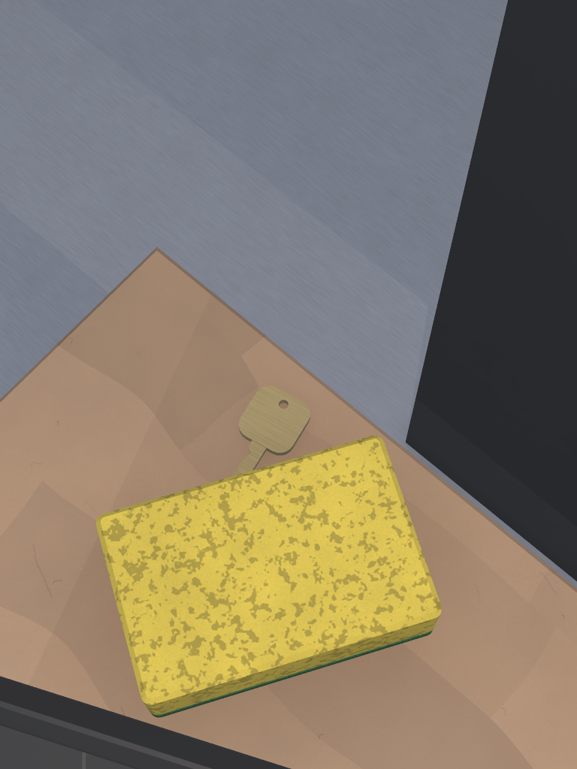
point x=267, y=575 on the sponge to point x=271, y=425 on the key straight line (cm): 7.8
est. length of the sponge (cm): 11.4
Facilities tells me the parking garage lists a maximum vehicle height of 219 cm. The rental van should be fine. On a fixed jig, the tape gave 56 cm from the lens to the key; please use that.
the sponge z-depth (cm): 50.4
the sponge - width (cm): 7.9
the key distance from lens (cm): 56
